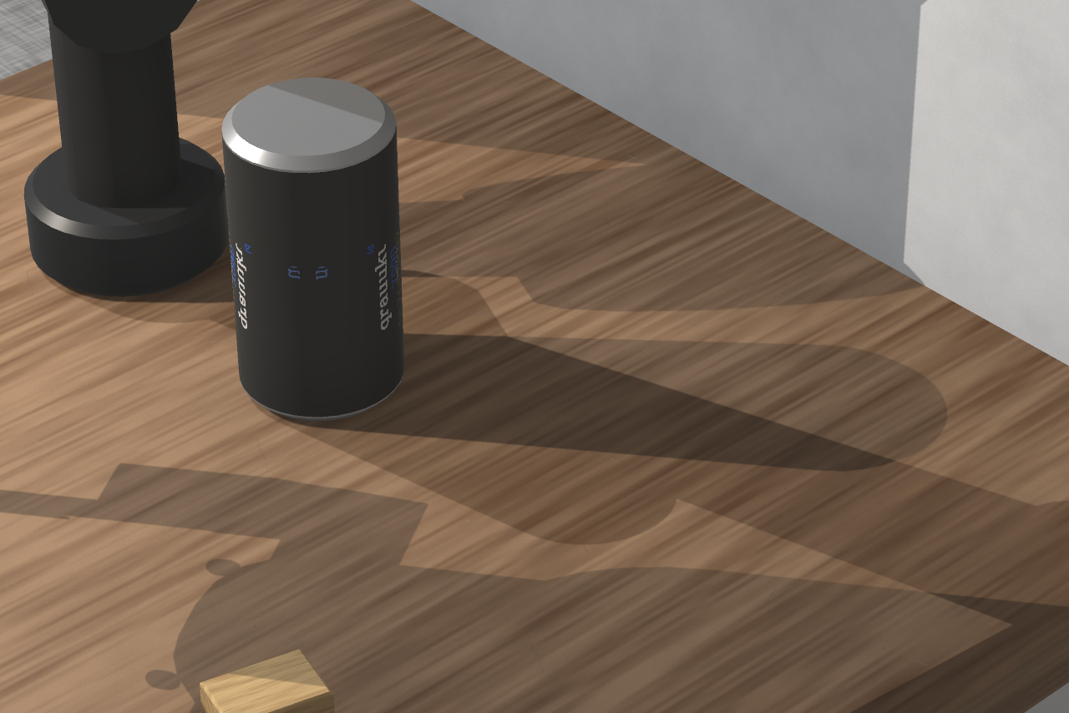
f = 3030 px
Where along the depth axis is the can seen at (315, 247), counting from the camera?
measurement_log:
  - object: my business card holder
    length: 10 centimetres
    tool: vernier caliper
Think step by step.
Physical size ≈ 13.4 cm
Opposite edges: (307, 77), (320, 420)
Apparent size = sqrt((320 - 307)^2 + (420 - 77)^2) = 343 px
Depth = focal length * physical size / apparent size = 3030 * 13.4 / 343 = 118.4 cm
